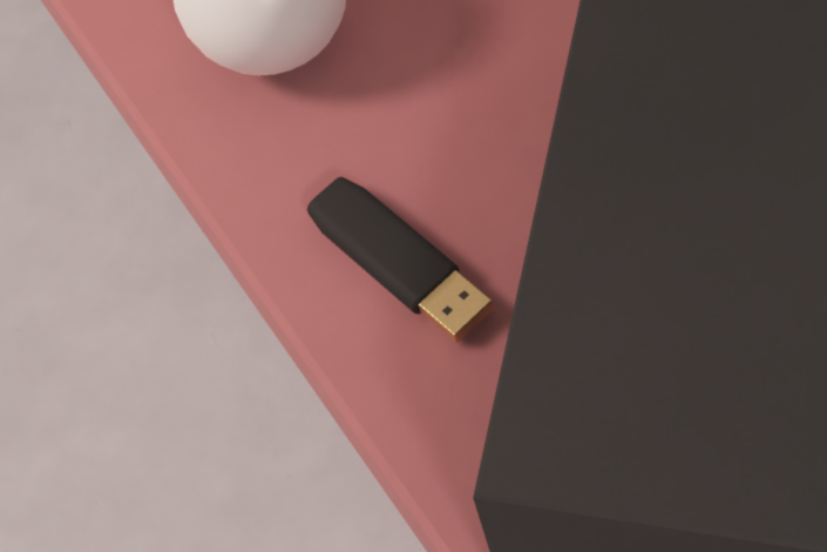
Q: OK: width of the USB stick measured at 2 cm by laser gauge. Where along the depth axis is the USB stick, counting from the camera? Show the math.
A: True size = 2.0 cm, as given
Edges: (379, 281), (419, 235)
Size in pixels = sqrt((419 - 379)**2 + (281 - 235)**2) = 61 px
Focal length ~ 1620 px
Distance = focal length * true size / size in pixels = 1620 * 2.0 / 61 = 53.1 cm
